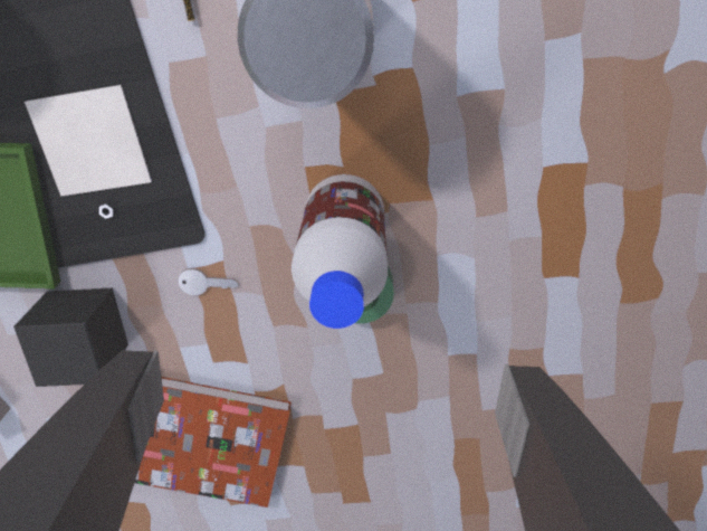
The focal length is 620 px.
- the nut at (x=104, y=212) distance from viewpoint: 46.2 cm.
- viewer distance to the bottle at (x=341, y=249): 35.7 cm.
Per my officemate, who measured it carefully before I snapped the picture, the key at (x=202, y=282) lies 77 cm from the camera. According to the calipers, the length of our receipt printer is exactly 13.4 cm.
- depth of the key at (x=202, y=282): 77 cm.
